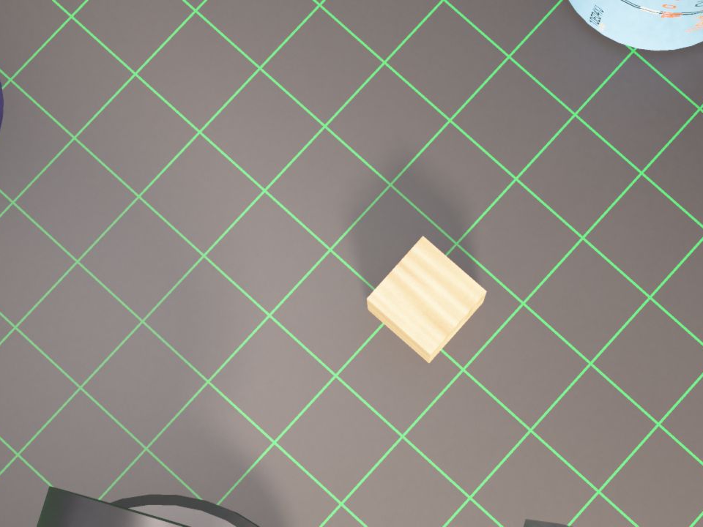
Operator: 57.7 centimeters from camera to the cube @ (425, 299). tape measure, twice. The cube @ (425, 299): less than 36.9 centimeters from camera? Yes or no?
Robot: No
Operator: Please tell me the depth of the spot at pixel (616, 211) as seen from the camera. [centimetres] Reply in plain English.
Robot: The depth is 60.4 centimeters.
